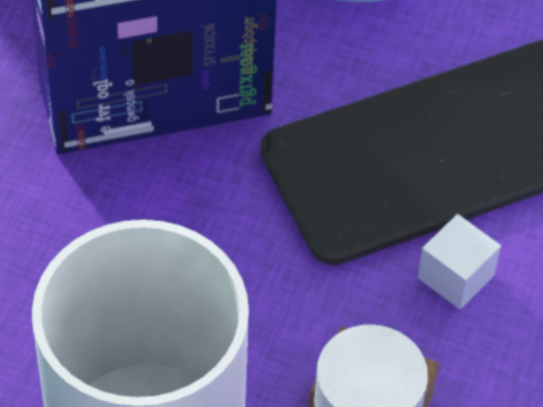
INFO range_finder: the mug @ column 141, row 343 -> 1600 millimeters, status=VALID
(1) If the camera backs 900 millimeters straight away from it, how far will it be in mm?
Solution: It works out to 2500 millimeters.
